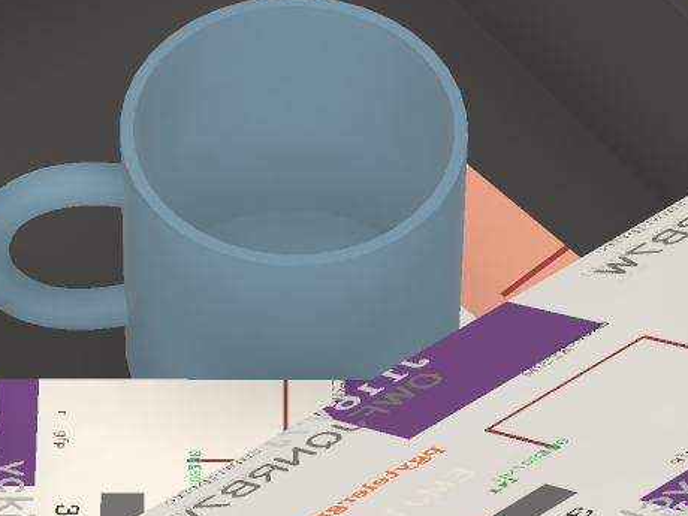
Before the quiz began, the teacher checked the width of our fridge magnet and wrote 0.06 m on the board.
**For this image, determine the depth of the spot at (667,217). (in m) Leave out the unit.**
1.43

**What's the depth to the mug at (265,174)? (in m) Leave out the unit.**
1.54

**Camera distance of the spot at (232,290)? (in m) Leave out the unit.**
1.45

